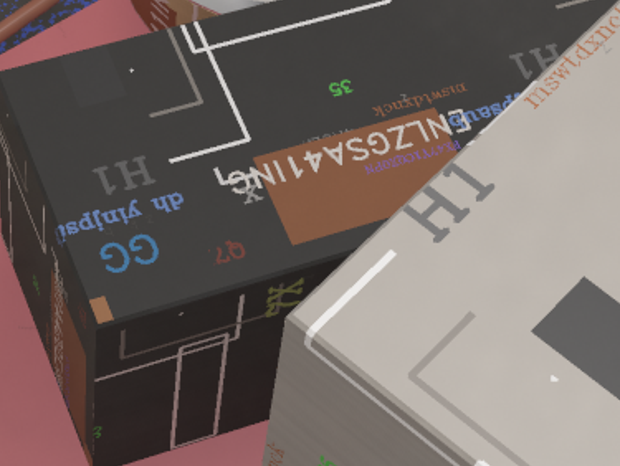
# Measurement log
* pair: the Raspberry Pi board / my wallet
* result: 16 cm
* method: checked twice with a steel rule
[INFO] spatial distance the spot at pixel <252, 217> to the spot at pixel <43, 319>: 8 cm
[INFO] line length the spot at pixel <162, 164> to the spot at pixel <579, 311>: 17 cm
